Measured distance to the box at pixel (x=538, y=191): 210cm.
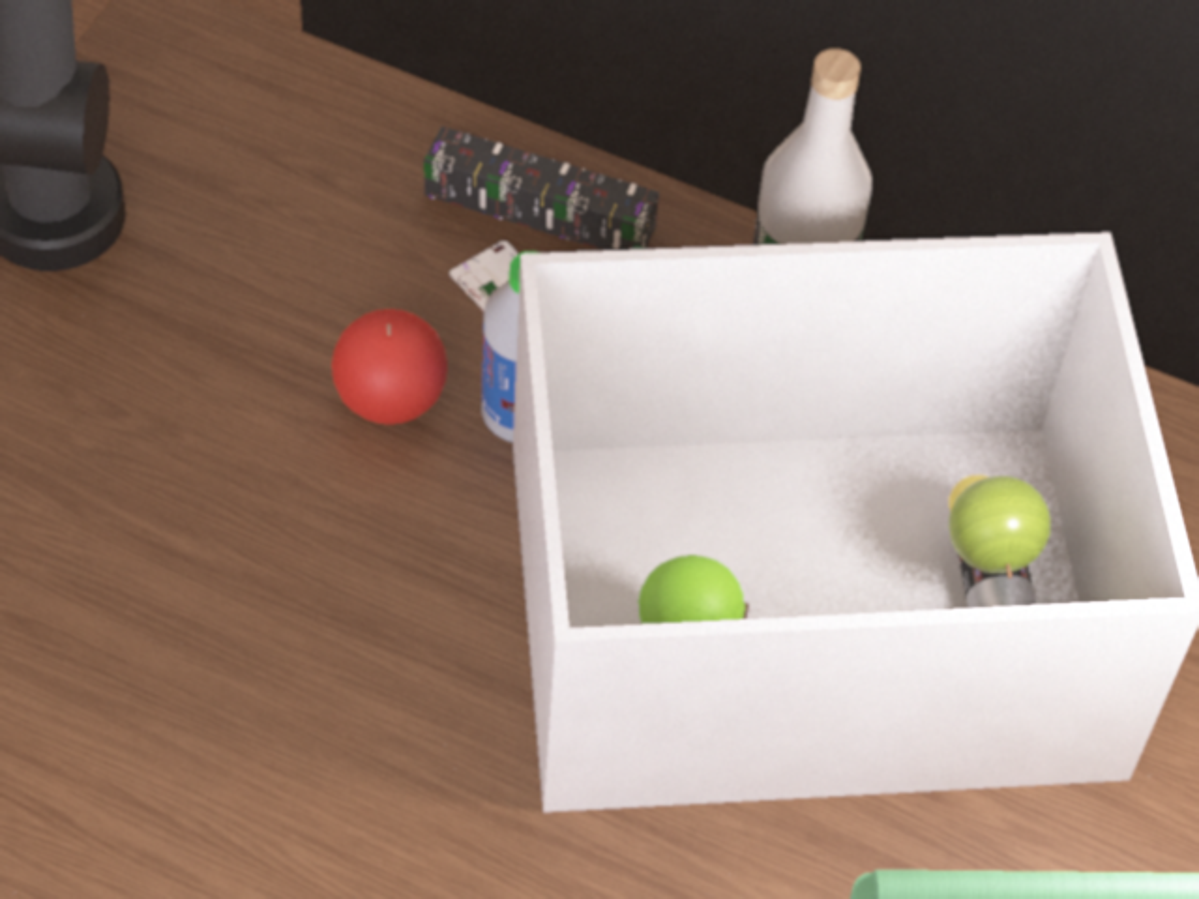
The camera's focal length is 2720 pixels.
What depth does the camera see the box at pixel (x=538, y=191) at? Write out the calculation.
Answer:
Distance ≈ 210.0 cm, as given
No estimate is needed, so the answer is 210.0 cm.
